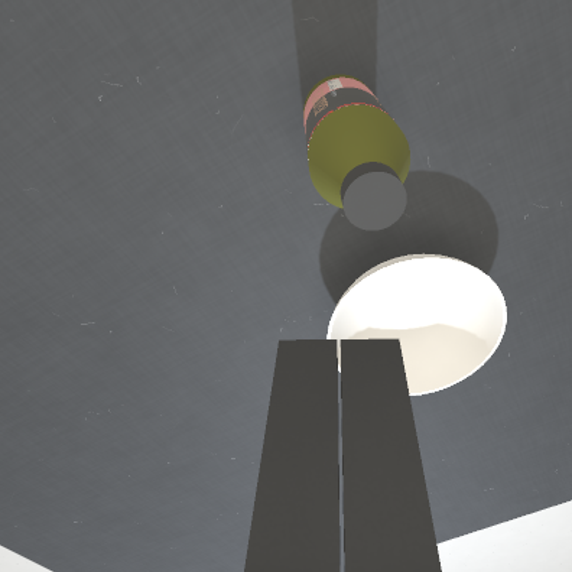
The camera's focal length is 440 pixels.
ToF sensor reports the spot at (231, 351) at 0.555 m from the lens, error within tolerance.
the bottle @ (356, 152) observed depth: 0.241 m
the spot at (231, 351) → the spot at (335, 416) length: 0.466 m
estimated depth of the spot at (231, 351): 0.555 m
